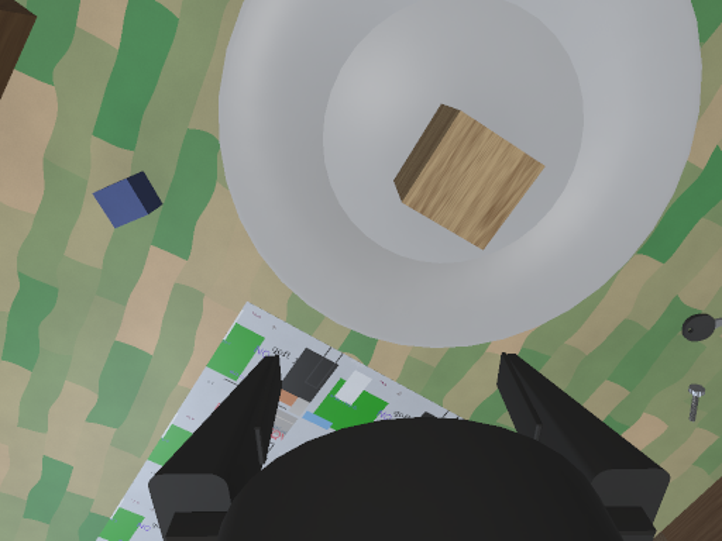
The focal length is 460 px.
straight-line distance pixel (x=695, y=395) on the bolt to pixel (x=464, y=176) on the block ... 254 mm
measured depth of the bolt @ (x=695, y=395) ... 323 mm
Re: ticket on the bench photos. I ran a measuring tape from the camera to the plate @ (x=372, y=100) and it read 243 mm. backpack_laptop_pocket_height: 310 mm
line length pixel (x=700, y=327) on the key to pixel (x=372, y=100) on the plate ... 262 mm
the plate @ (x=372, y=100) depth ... 243 mm
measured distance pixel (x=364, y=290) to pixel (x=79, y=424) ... 235 mm
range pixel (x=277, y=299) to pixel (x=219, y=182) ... 81 mm
